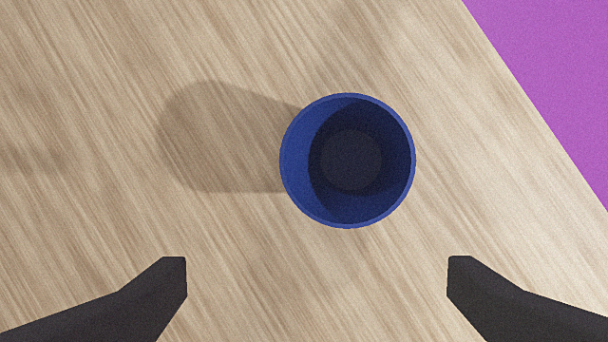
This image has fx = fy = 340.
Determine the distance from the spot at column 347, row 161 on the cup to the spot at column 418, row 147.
2.5 in
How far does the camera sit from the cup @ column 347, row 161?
12.4 in
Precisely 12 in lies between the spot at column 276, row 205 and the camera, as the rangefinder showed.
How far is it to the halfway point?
6 in
